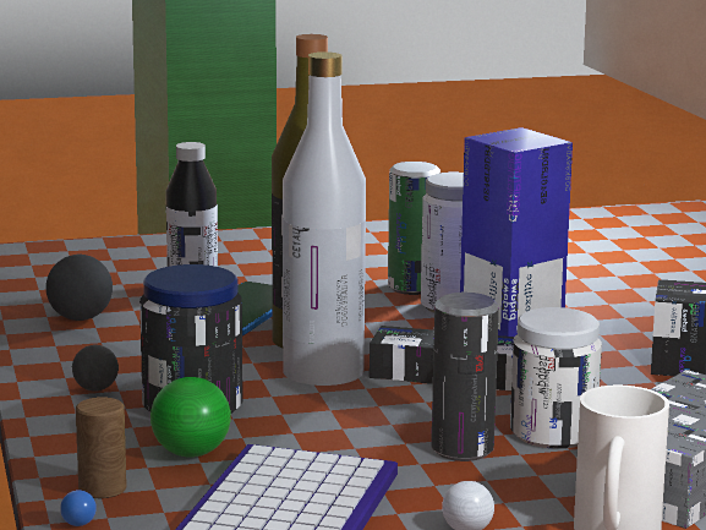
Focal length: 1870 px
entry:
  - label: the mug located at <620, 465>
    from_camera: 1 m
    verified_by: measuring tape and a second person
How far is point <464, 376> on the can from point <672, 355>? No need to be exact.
0.2 m
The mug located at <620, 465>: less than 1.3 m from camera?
yes
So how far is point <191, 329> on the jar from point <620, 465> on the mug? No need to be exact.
0.3 m
